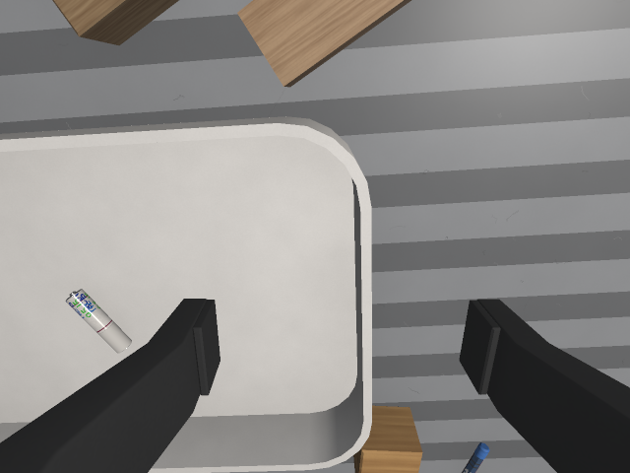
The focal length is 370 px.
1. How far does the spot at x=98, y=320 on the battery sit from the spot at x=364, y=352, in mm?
156
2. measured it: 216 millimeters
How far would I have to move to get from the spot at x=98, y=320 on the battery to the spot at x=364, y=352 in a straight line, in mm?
216
